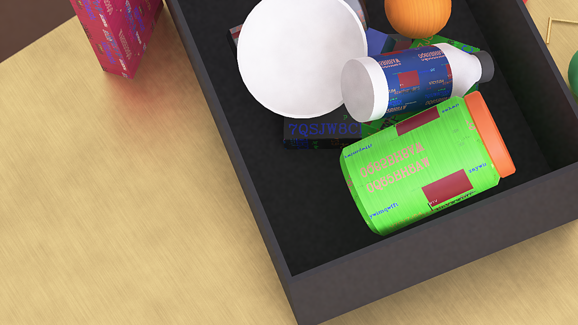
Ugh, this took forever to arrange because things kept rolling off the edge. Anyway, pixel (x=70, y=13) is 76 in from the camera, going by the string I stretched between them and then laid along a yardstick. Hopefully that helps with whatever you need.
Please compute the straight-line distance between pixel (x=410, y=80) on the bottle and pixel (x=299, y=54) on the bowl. 4.7 in
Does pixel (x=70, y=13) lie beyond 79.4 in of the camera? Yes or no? No
